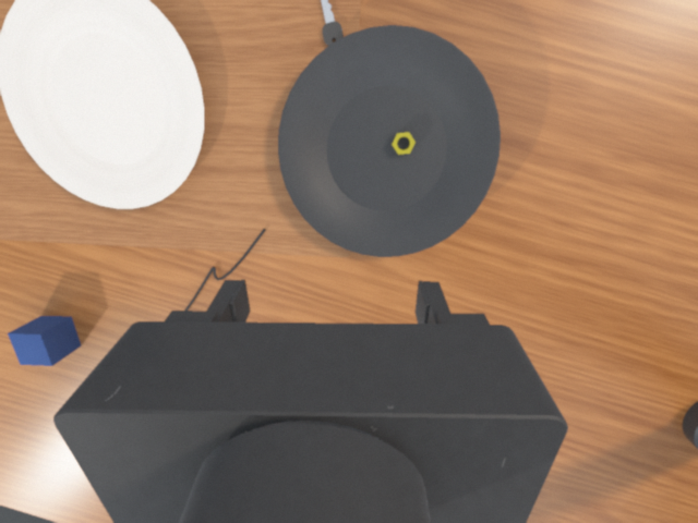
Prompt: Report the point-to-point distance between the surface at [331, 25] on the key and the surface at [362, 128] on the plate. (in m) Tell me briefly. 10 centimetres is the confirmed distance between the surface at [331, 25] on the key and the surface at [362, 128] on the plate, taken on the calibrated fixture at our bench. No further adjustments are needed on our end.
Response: The stated value is 0.1 m.

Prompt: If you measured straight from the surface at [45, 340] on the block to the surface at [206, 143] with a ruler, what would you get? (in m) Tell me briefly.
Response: It comes to 0.347 m.

